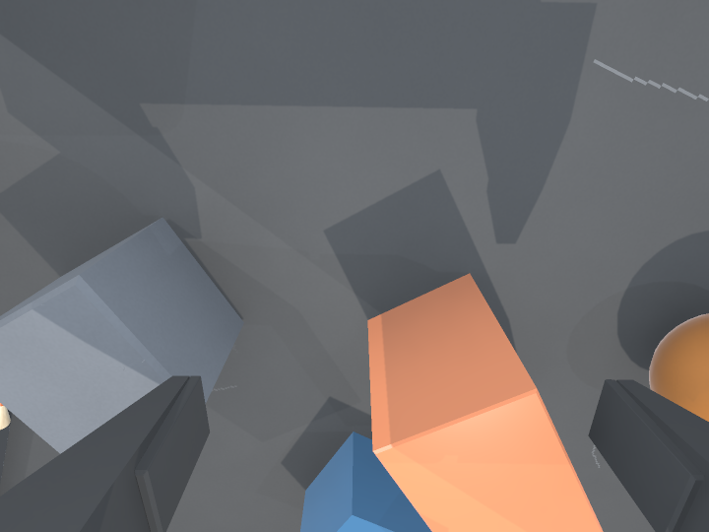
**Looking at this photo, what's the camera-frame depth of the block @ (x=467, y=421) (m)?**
0.076 m.

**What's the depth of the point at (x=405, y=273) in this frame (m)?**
0.119 m or so.

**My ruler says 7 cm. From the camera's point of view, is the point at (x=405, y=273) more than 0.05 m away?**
Yes

